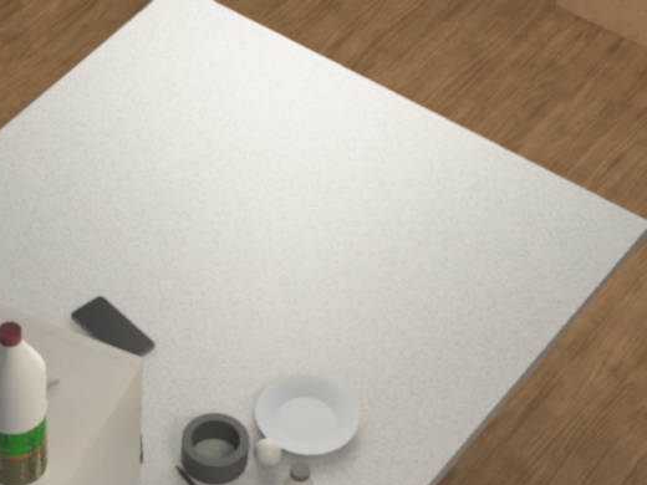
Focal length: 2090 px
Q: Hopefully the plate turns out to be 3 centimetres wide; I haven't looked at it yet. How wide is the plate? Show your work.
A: Distance ≈ 329.1 cm
Opposite edges: (255, 414), (358, 414)
Size in the image = 358 - 255 = 103 px
Actual size = distance * size in the image / focal length = 329.1 * 103 / 2090 = 16.2 cm
